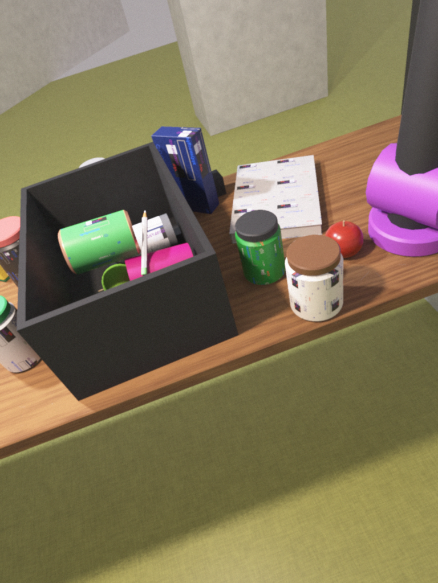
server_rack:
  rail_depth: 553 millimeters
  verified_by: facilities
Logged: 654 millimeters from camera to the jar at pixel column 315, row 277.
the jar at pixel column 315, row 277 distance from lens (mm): 654
